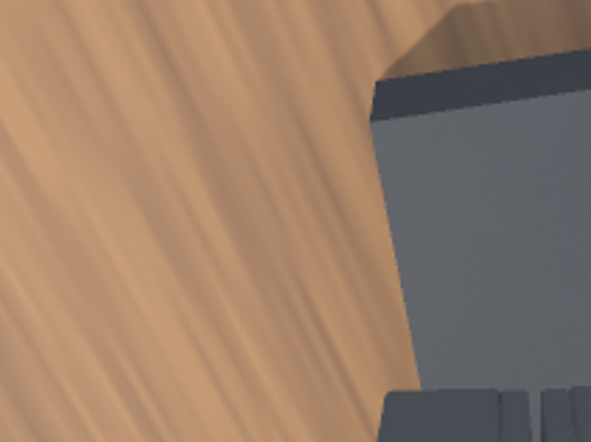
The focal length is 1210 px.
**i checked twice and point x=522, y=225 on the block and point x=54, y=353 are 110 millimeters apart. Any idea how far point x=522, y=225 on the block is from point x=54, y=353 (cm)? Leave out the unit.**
11

